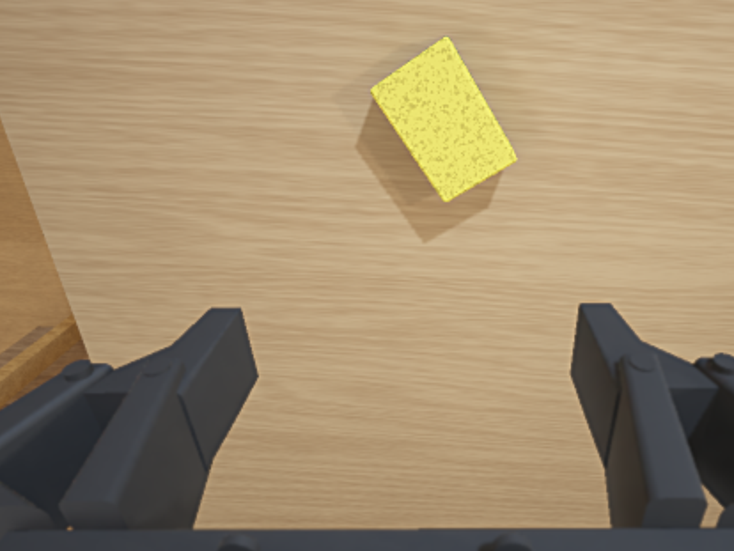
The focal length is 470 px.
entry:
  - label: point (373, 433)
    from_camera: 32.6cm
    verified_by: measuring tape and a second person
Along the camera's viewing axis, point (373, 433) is 32.6cm out.
